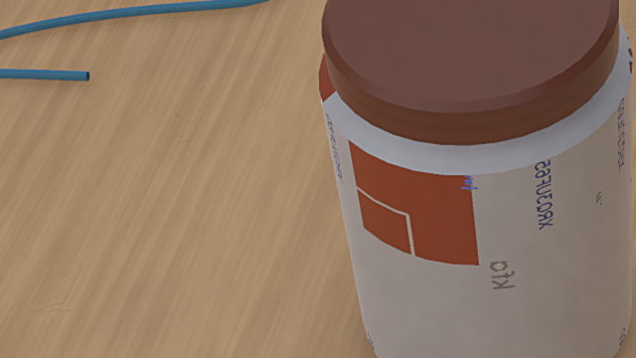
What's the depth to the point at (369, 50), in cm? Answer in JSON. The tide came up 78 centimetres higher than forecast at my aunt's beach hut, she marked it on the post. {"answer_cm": 38.4}
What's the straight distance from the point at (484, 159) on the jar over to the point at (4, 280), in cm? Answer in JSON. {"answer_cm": 20.7}
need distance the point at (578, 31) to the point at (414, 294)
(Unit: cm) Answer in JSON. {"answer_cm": 8.7}
